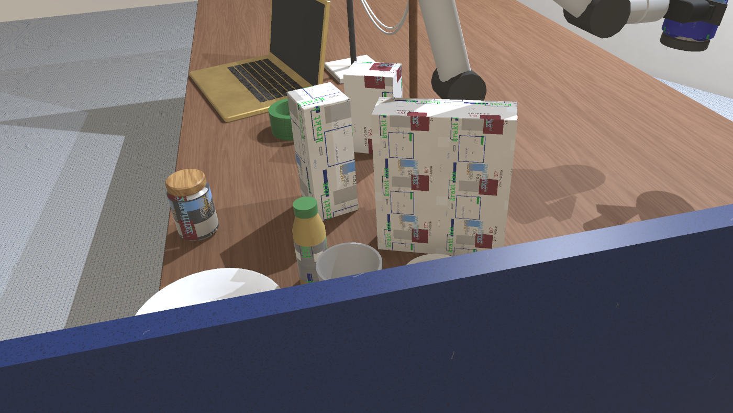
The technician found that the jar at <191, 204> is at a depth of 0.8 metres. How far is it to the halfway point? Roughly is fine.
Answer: That would be 0.4 metres.
